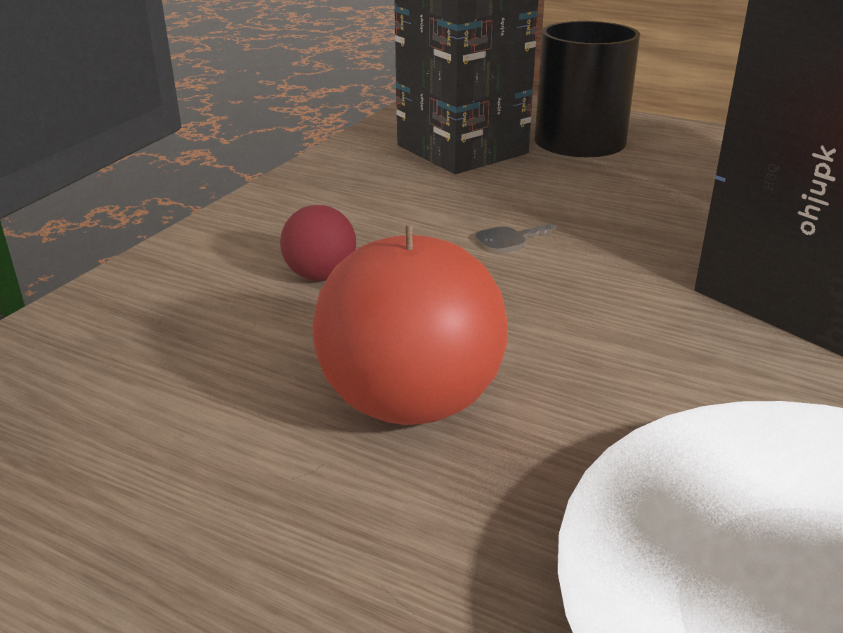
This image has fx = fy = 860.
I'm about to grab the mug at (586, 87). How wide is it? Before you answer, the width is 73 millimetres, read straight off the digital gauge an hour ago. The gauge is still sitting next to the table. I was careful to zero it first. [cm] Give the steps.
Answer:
Physical size ≈ 7.3 cm, as given
So the width is 7.3 cm.
